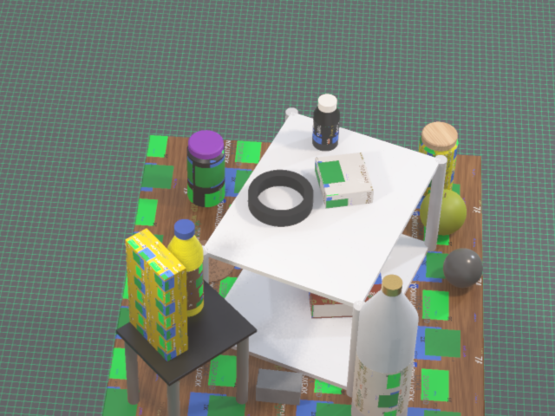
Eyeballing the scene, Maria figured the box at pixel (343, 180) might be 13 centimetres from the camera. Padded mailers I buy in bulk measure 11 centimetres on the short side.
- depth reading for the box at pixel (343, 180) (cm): 289
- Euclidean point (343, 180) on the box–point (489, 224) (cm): 122
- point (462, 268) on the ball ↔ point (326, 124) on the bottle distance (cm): 34
